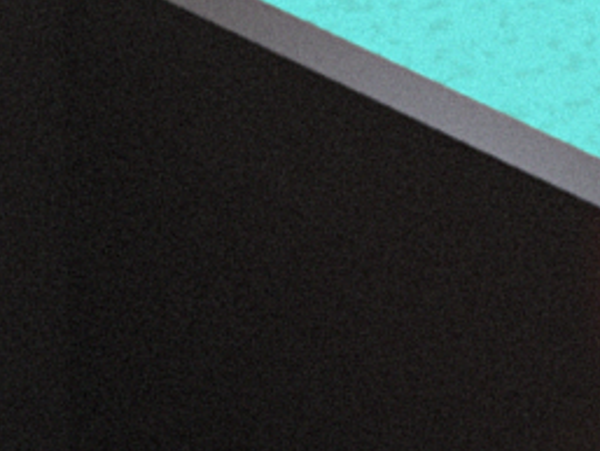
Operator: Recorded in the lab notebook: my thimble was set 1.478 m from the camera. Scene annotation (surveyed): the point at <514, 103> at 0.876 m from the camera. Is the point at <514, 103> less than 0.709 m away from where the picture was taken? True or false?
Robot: false
